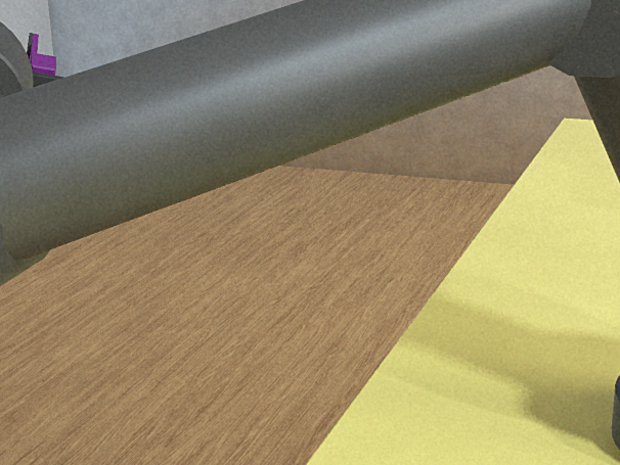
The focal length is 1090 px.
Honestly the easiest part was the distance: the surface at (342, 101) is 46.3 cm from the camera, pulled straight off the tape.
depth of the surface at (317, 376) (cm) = 249.1
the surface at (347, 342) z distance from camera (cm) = 265.7
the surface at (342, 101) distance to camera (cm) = 46.3
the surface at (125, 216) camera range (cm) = 45.1
